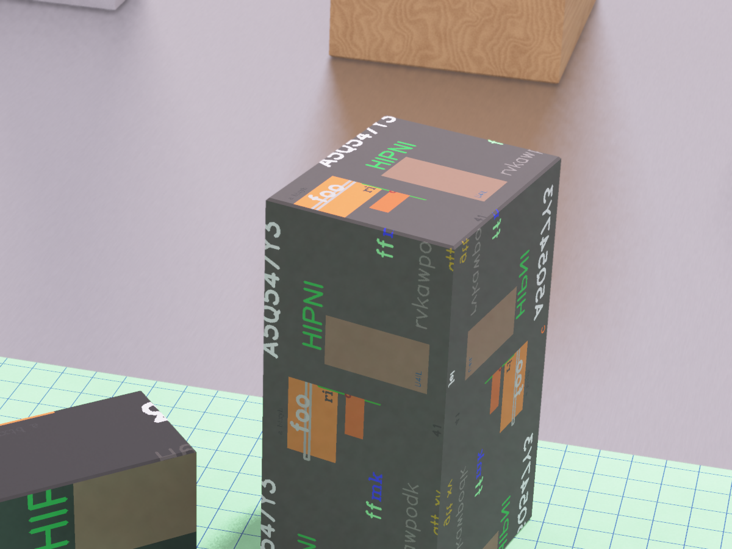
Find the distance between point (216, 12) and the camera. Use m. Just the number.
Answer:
3.728
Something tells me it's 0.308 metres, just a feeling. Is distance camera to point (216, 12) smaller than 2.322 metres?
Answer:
nope
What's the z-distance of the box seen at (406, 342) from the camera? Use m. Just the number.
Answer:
0.652
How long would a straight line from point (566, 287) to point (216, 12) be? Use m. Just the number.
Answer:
1.137
